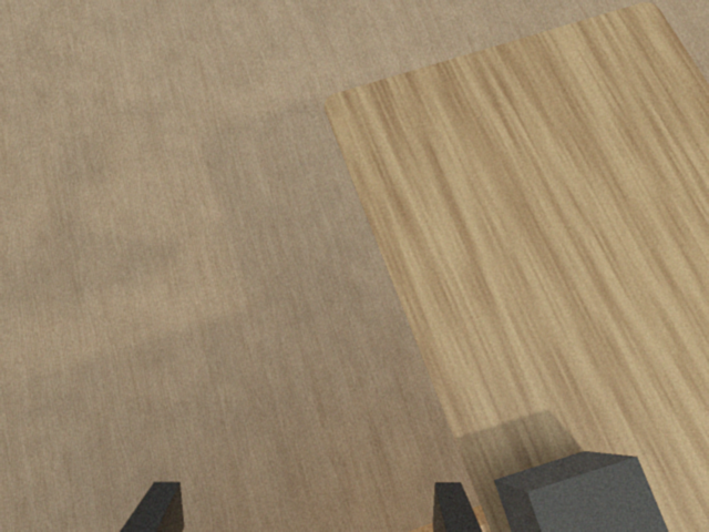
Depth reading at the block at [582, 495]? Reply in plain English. The depth is 18.1cm.
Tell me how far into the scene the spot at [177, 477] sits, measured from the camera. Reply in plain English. Maybe 79.7cm.
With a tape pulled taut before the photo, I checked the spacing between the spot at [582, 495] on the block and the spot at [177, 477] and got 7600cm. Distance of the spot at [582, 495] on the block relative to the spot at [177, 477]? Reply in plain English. 7600cm can't be right. It looks like about 75.1cm.
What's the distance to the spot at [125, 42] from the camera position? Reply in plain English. Roughly 103.4cm.
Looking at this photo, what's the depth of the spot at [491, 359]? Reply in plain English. Close to 23.7cm.
